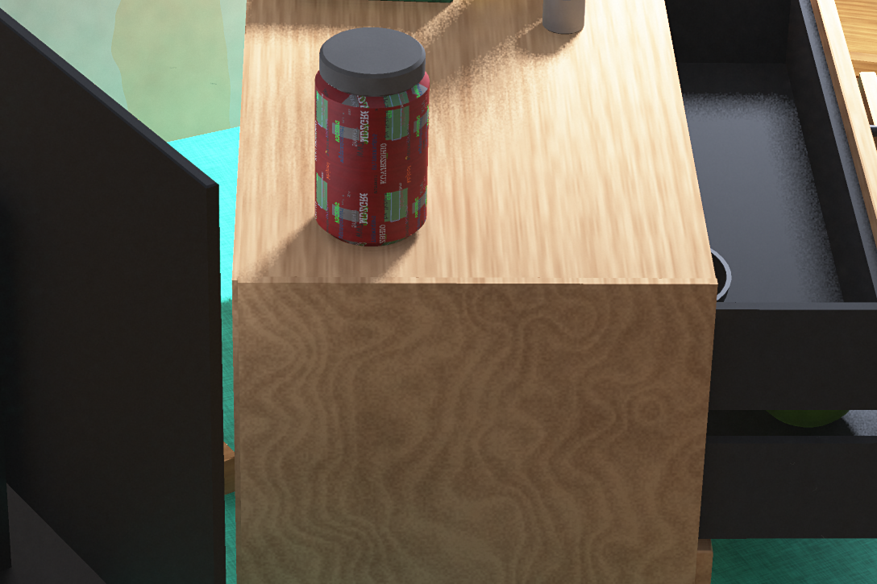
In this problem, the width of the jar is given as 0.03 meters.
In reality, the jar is 0.03 meters wide.
